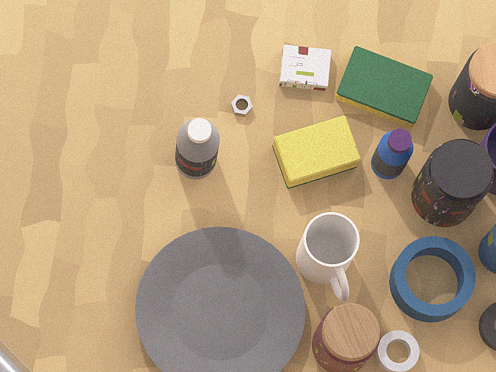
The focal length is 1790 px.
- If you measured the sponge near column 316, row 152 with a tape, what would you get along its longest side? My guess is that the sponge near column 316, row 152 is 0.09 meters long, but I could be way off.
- 0.11 meters, roughly.
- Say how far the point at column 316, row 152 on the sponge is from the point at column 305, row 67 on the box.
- Just about 0.13 meters.
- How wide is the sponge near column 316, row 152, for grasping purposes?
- That'd be about 0.07 meters.
